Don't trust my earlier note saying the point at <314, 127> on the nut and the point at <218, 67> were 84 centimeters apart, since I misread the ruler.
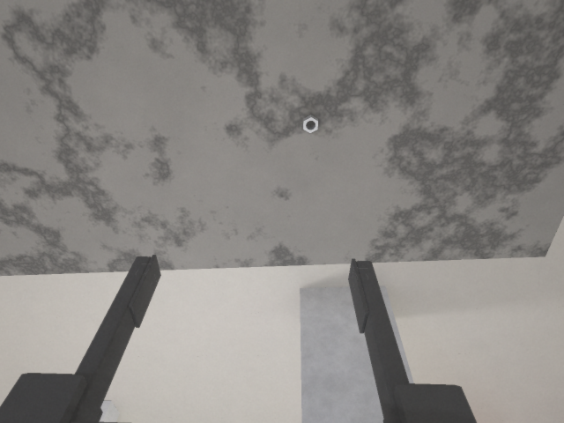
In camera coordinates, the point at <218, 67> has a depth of 28.8 centimeters.
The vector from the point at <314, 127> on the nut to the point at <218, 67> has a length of 9.7 centimeters.
